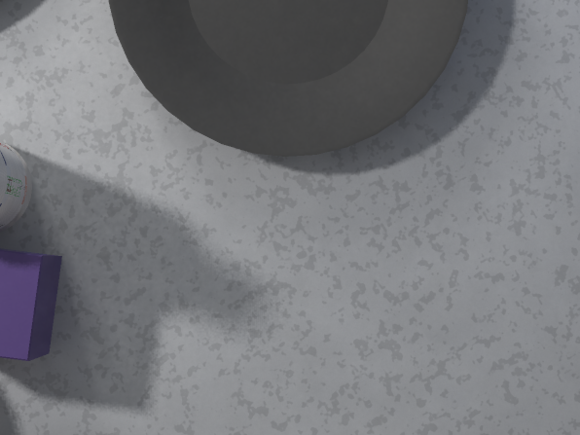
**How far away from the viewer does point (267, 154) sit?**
Close to 718 millimetres.

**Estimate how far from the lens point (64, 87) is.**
Depth: 742 millimetres.

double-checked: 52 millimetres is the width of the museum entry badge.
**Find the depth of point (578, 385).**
The camera is 738 millimetres from point (578, 385).

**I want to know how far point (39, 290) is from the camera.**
That's 679 millimetres.

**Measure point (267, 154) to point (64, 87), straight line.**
138 millimetres or so.

